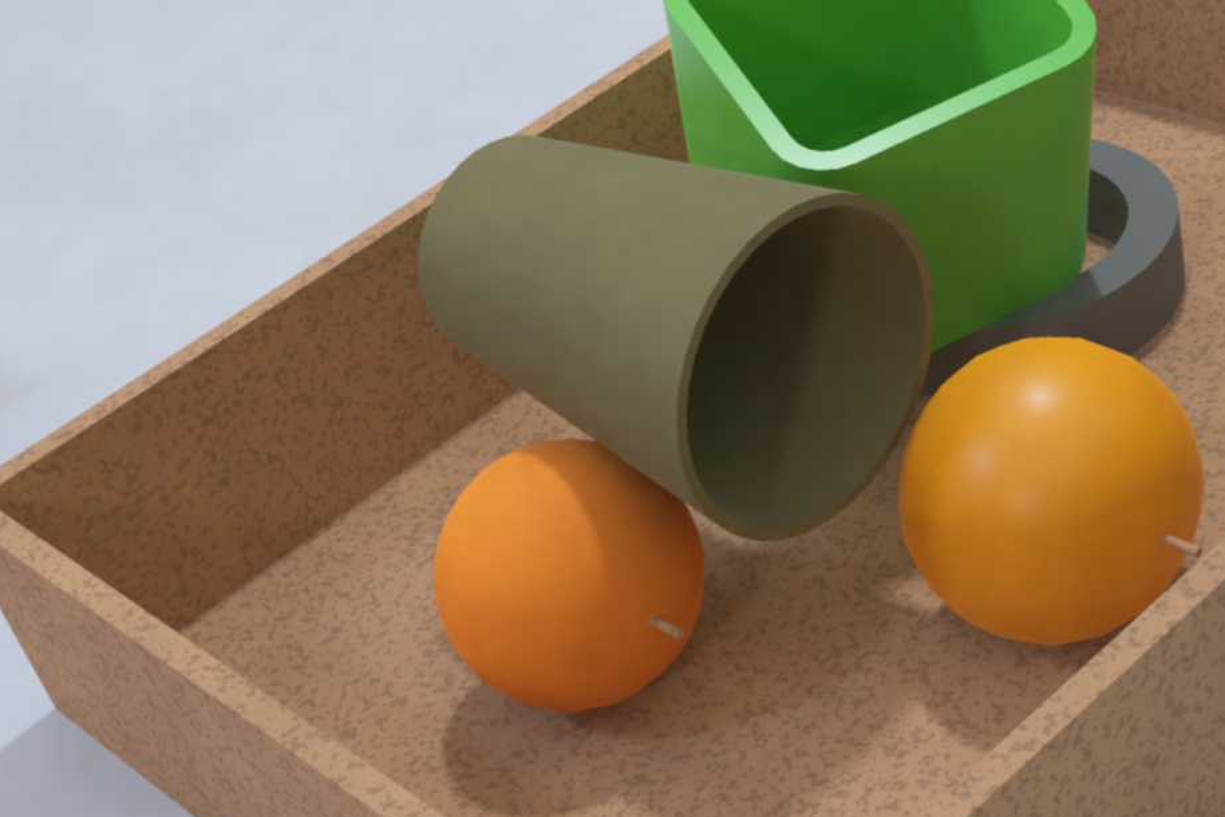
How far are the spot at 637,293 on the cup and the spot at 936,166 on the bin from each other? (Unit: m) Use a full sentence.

As the crow flies, the spot at 637,293 on the cup to the spot at 936,166 on the bin is 0.102 m.

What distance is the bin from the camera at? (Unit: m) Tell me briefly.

The bin is at a depth of 0.576 m.

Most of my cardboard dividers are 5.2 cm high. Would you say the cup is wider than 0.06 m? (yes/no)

Yes

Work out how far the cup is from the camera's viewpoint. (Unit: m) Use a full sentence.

The distance from the camera to the cup is 0.518 m.

